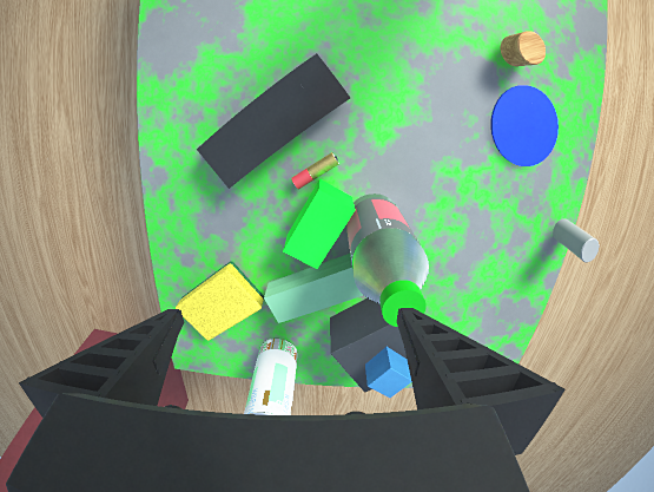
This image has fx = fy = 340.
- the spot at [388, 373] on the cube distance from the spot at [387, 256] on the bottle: 152 millimeters
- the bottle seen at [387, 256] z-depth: 243 millimeters
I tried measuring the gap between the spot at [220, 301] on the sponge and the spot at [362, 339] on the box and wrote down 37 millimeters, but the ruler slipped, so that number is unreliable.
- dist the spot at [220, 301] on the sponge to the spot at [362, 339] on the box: 171 millimeters
